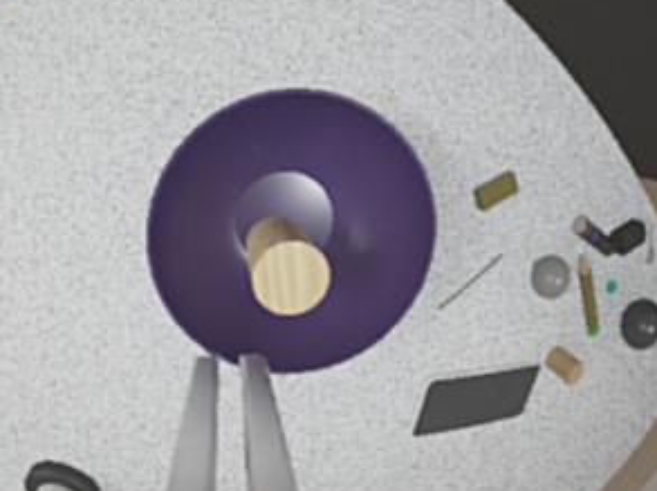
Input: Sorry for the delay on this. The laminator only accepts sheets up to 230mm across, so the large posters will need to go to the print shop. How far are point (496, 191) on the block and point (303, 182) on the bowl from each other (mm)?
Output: 167mm
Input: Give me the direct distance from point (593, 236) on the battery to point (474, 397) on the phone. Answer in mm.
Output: 205mm
